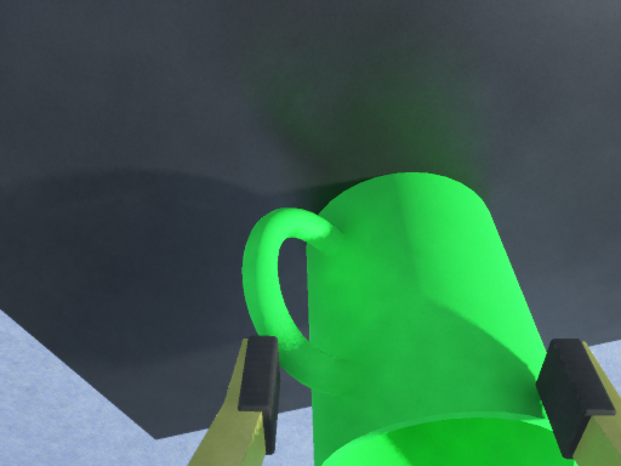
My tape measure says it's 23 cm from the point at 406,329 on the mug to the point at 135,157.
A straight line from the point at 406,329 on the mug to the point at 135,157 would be 23 cm long.
